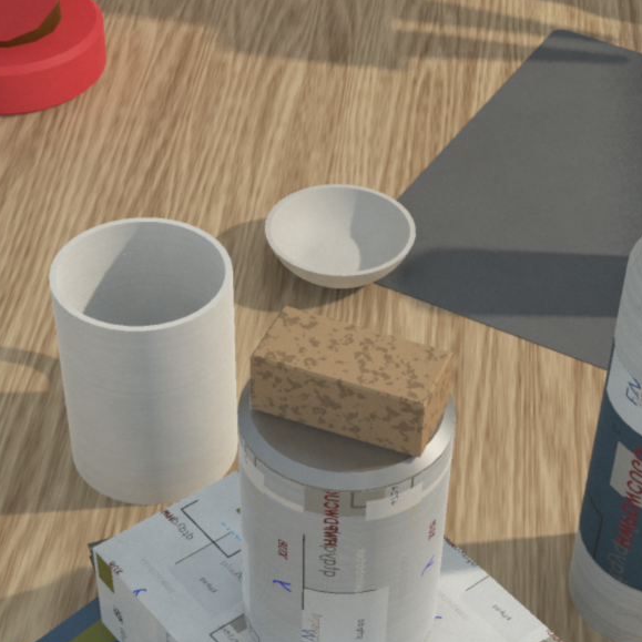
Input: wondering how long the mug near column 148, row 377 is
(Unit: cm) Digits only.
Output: 13.5
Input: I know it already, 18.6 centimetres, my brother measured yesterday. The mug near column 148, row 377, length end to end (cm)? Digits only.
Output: 18.6
